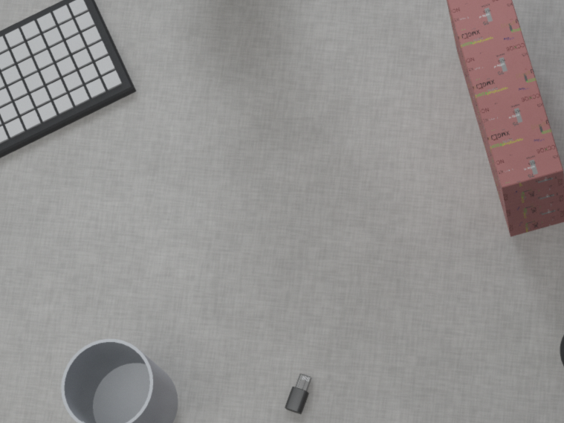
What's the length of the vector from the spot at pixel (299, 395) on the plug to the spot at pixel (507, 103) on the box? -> 0.36 m
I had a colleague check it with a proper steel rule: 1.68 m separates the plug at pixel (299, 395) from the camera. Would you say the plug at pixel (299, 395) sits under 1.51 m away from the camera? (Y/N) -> N
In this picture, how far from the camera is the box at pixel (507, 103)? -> 1.57 m
